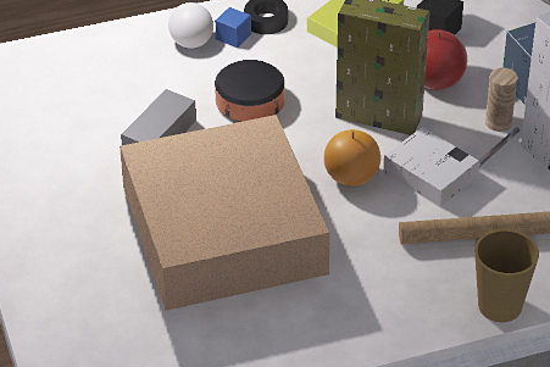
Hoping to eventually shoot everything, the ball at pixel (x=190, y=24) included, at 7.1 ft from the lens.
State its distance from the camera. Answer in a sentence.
In camera coordinates, the ball at pixel (x=190, y=24) has a depth of 7.3 ft.

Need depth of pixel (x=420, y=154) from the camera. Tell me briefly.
Measured from the camera, pixel (x=420, y=154) is 6.8 ft away.

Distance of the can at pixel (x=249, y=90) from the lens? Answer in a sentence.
Relative to the camera, the can at pixel (x=249, y=90) sits at a depth of 7 ft.

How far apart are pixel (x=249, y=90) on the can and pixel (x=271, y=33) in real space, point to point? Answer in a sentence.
The Euclidean distance from pixel (x=249, y=90) on the can to pixel (x=271, y=33) measures 0.5 ft.

